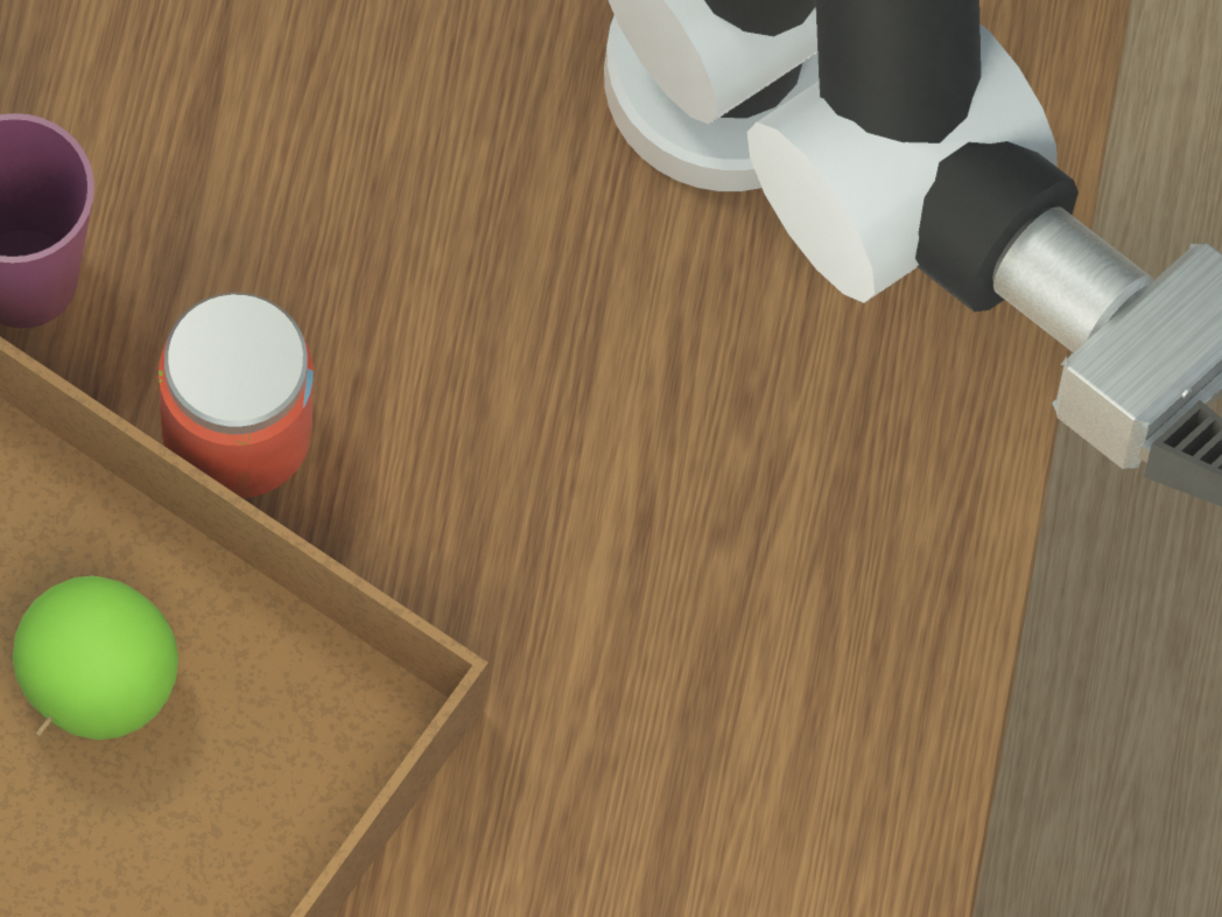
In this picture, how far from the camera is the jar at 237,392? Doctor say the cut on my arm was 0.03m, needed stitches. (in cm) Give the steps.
Real size ≈ 7.0 cm
Opposite edges: (160, 395), (311, 395)
Apparent size = 311 - 160 = 151 px
Focal length ≈ 5900 px
Depth = focal length × real size / apparent size = 5900 × 7.0 / 151 = 273.5 cm
